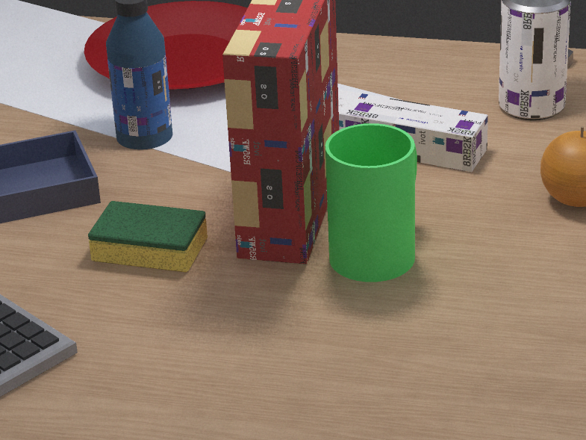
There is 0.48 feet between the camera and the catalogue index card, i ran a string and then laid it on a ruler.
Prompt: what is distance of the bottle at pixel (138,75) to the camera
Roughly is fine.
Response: Approx. 5 feet.

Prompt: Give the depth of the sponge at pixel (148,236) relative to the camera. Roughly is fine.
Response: Approx. 5 feet.

